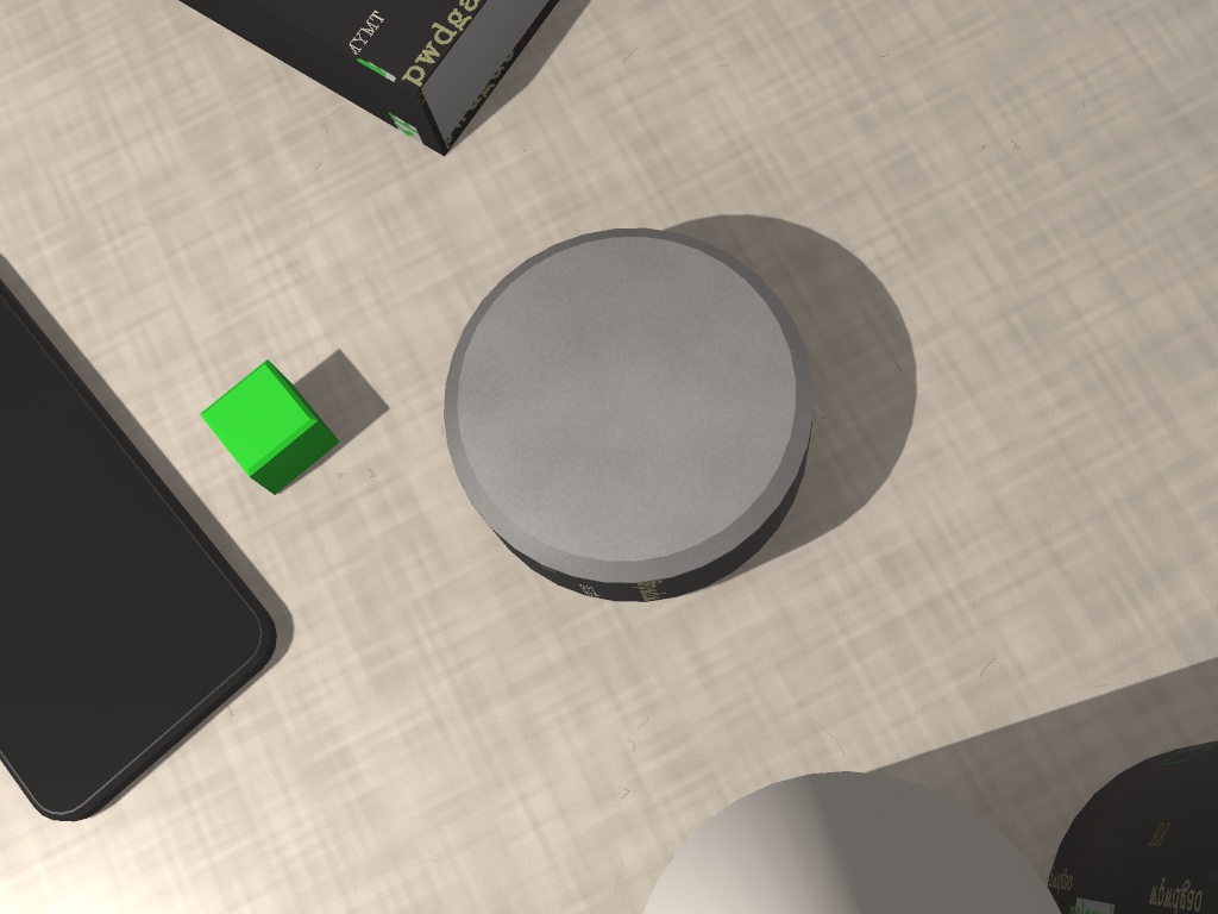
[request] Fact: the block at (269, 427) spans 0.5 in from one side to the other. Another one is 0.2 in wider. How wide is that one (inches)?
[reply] 0.7 in
